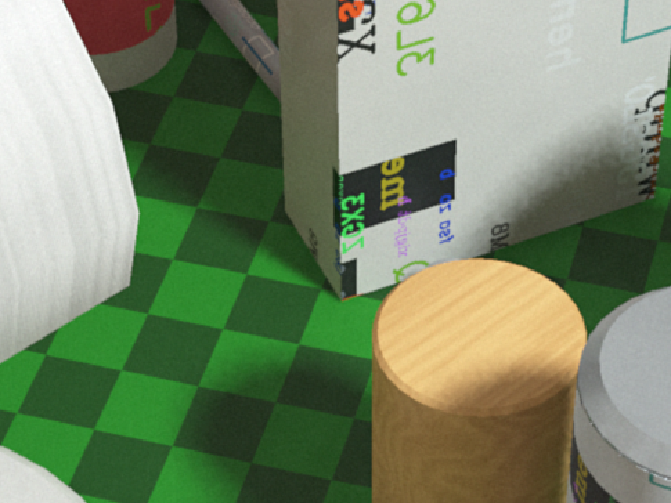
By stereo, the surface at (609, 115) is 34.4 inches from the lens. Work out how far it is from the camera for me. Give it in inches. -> 34.4 inches.
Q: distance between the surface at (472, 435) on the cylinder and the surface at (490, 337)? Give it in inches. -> 1.2 inches.
